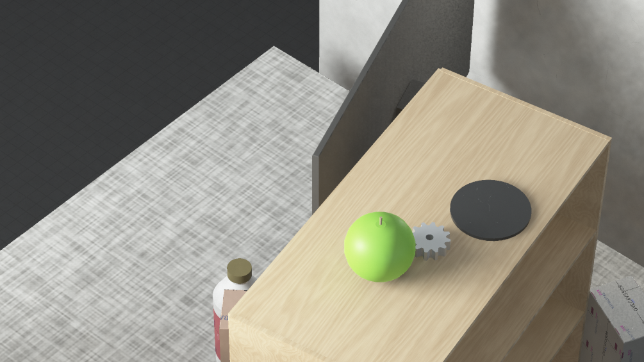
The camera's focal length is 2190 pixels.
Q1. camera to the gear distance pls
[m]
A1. The gear sits about 2.29 m away.

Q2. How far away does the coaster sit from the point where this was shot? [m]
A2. Maybe 2.34 m.

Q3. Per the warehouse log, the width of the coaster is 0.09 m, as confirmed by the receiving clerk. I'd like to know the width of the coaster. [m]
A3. 0.09 m wide.

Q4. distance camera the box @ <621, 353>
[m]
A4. 2.68 m from the camera.

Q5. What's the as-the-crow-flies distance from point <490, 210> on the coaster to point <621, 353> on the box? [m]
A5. Straight line: 0.35 m.

